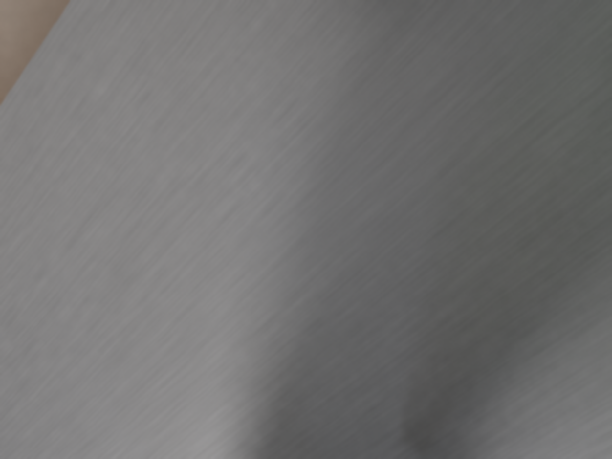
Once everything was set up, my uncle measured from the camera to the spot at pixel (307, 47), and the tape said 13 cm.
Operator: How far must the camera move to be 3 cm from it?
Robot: That comes to 10 cm.
